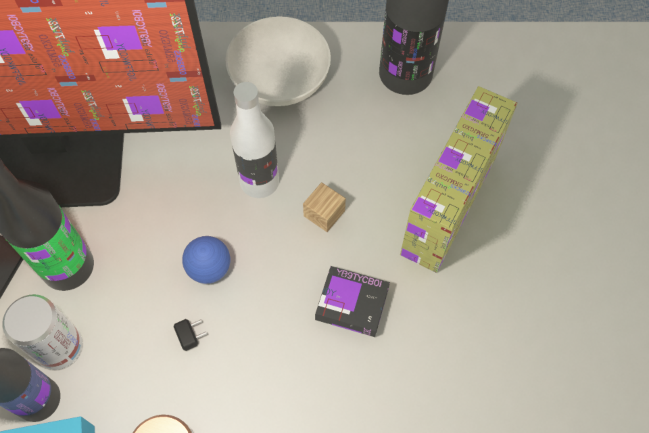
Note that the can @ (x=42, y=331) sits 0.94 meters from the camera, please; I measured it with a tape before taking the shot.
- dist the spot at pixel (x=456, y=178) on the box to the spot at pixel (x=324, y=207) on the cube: 0.203 meters
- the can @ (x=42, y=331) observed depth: 0.94 meters
